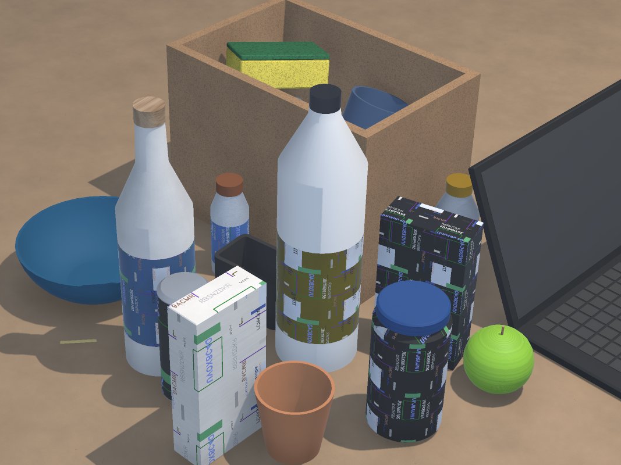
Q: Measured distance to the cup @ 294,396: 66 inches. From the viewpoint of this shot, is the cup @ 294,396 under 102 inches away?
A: yes
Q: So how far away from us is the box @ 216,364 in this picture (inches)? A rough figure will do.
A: 61 inches from the camera.
